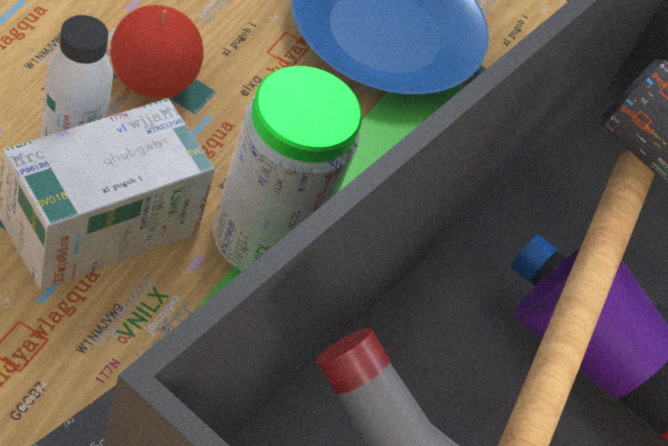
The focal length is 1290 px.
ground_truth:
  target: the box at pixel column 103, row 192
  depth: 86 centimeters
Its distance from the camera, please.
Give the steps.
Distance ≈ 86.0 cm (as stated)
So the depth is 86.0 cm.
